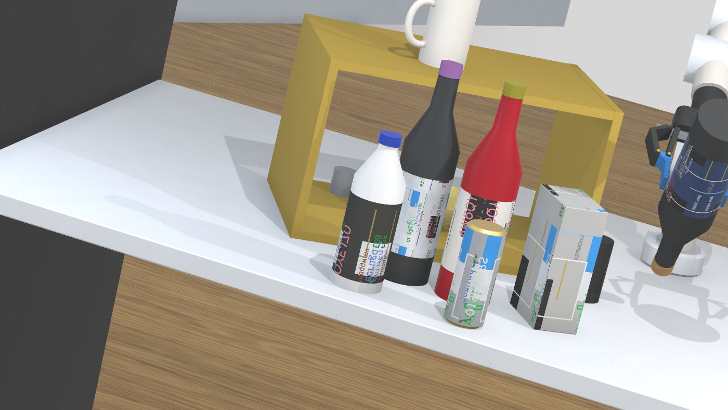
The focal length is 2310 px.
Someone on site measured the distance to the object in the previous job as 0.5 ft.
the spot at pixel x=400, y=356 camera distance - 15.5 ft
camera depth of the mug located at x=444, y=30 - 10.5 ft
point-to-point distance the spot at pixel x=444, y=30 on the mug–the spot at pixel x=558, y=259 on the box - 1.3 ft
